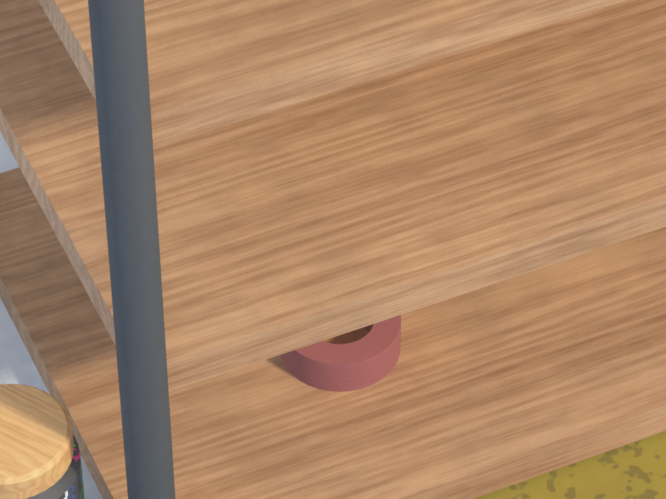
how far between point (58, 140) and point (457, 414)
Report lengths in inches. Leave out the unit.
8.9
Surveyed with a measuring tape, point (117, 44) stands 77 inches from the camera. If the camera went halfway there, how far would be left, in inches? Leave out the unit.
38.5
